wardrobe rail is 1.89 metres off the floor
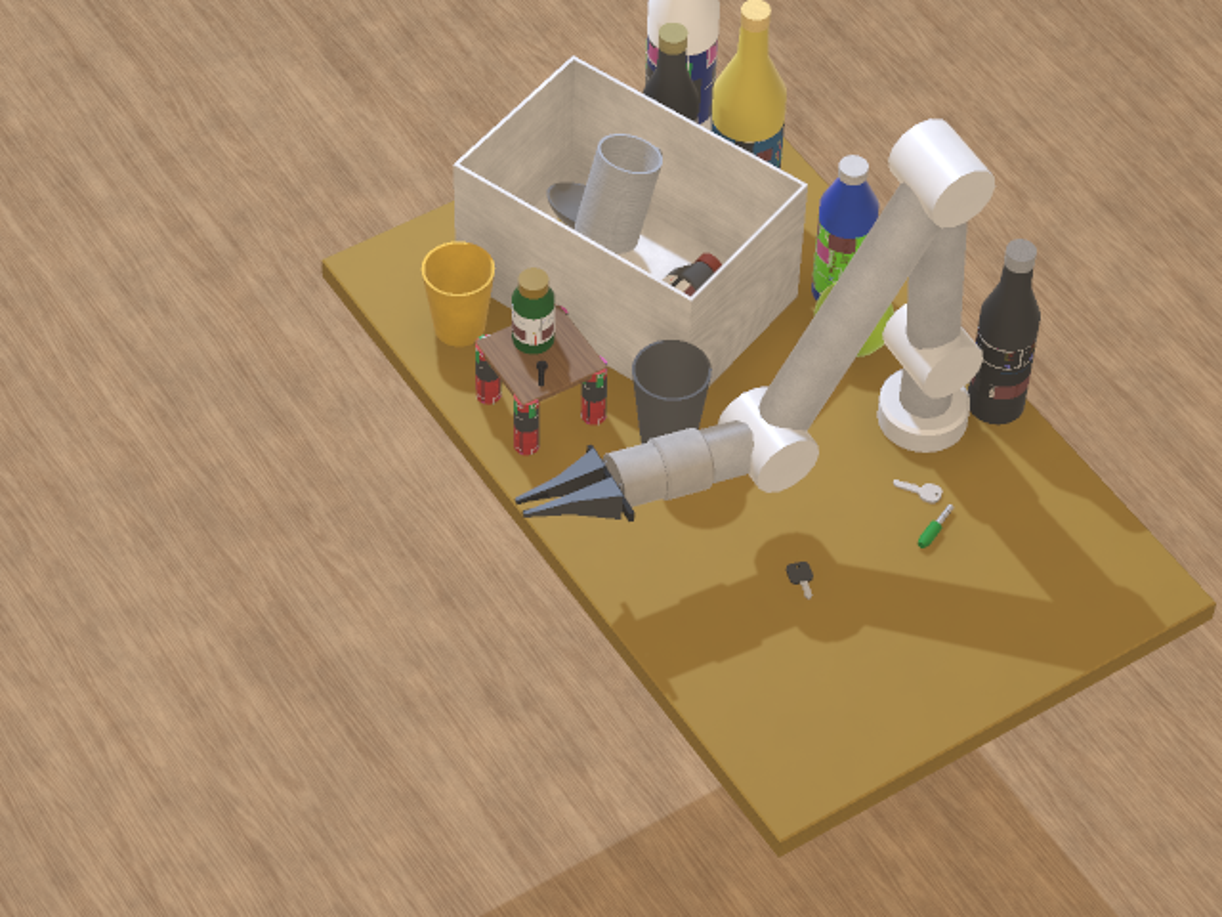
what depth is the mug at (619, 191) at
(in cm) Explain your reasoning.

Real size ≈ 11.5 cm
Edge pixels: (602, 244), (635, 137)
Size in the image = √((635 − 602)² + (244 − 137)²) = 112 px
Focal length ≈ 3370 px
Depth = focal length × real size / size in the image = 3370 × 11.5 / 112 = 346.0 cm
